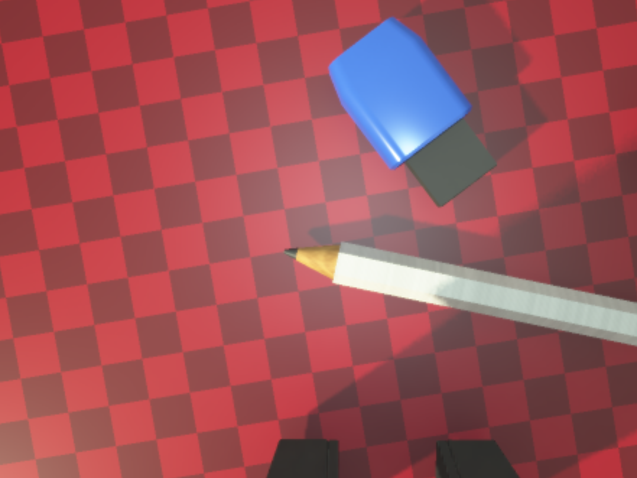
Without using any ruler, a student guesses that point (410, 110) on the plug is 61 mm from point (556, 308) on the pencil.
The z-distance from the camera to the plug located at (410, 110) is 113 mm.
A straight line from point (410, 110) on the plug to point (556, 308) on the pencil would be 46 mm long.
